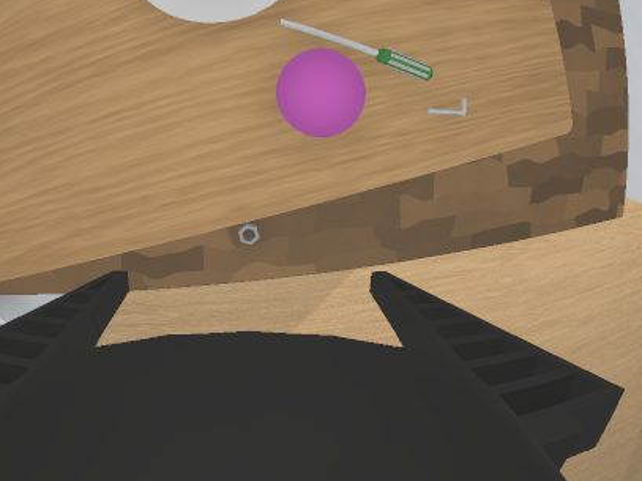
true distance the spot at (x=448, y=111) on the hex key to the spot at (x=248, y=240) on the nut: 8.2 inches.
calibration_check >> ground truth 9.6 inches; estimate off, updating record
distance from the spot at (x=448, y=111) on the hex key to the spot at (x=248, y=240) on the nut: 9.6 inches.
